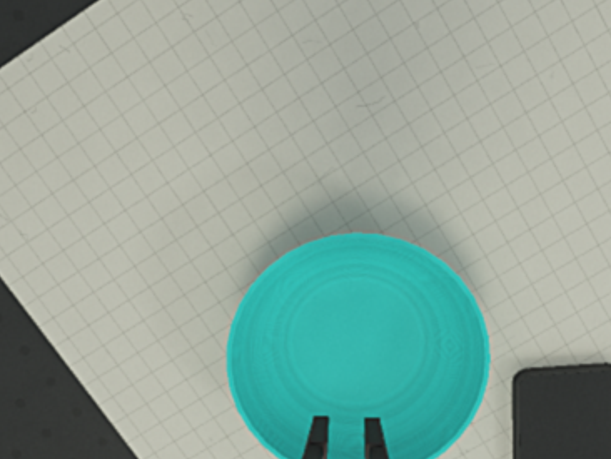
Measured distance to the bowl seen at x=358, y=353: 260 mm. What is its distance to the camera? 260 mm
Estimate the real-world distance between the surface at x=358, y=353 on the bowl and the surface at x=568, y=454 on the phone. 151 mm
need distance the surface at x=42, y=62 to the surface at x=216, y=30 102 mm
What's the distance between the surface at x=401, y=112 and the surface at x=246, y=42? 98 mm
